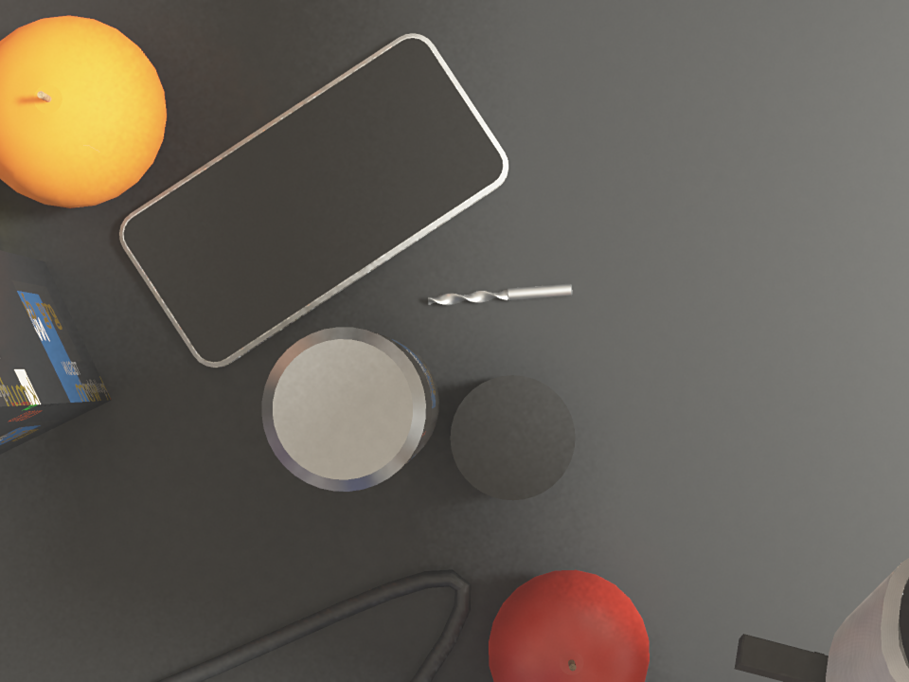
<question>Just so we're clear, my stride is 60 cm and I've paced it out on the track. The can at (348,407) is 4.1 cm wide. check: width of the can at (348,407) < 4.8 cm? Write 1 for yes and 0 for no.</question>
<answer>1</answer>
